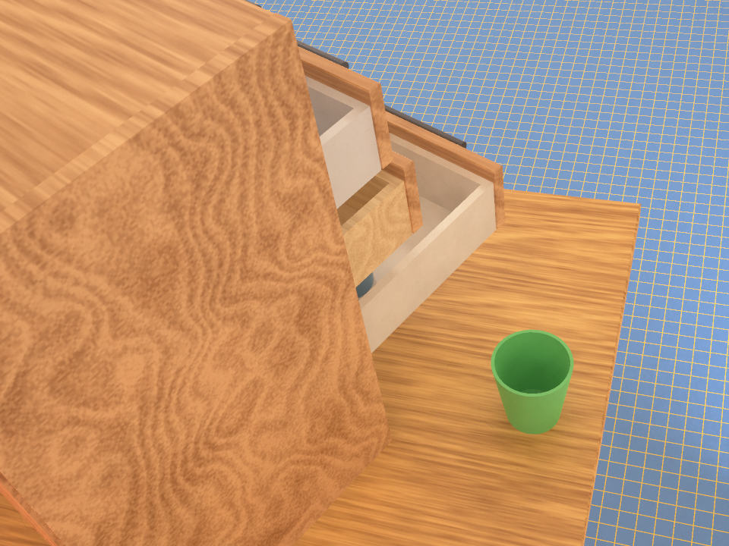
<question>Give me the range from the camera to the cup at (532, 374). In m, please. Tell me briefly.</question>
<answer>Estimated at 0.884m.</answer>
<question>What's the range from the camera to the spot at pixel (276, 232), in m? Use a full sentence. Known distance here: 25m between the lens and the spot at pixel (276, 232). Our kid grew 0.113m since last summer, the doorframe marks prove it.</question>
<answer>Roughly 0.617m. The 25m figure must have the wrong number or unit.</answer>
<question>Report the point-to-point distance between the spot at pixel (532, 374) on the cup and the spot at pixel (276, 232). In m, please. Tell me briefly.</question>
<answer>0.364m</answer>
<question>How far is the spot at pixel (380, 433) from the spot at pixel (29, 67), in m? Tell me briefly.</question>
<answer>Close to 0.462m.</answer>
